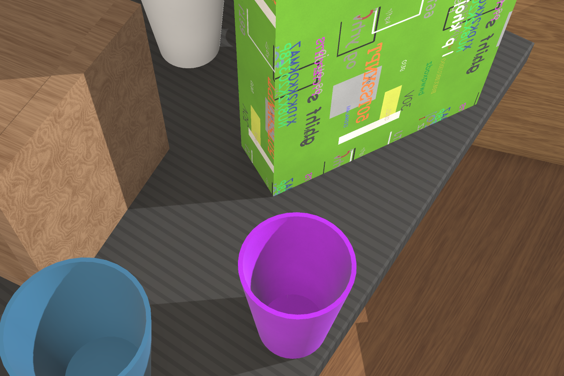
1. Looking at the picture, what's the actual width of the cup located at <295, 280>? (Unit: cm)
7.1
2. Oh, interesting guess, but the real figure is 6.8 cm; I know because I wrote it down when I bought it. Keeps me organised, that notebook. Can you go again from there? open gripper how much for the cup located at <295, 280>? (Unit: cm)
6.8
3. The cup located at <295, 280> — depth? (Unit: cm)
50.5
